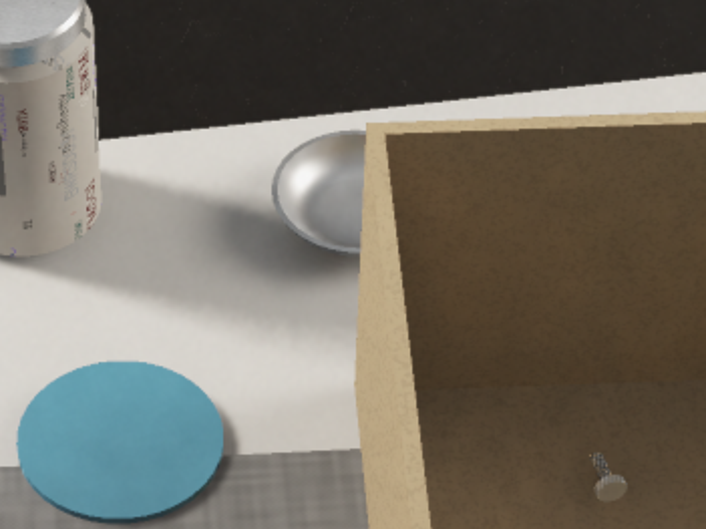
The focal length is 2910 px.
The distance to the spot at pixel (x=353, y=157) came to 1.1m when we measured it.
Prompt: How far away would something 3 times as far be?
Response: 3.3m.

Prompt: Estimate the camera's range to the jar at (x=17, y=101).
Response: 1m.

